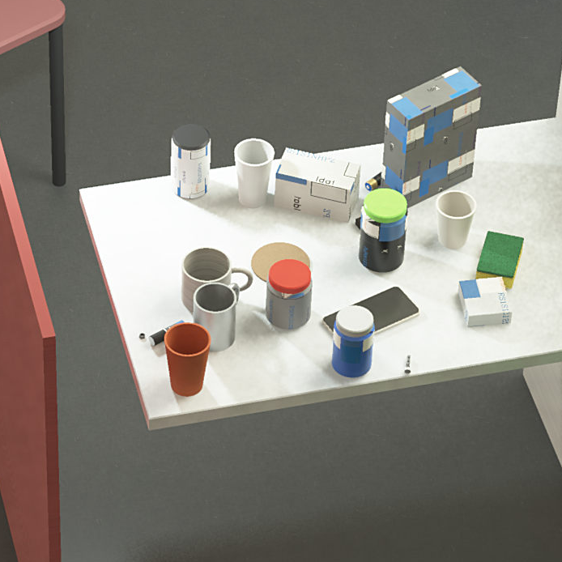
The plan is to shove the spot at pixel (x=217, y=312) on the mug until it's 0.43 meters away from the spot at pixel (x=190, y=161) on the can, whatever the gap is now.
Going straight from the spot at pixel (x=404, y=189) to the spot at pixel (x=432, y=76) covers 1.35 meters.
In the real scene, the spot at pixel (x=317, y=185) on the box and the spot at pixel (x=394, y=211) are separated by 0.19 meters, point to point.
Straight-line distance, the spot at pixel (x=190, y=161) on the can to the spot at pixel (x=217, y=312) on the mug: 0.36 meters.
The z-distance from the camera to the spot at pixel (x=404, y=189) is 5.38 meters.
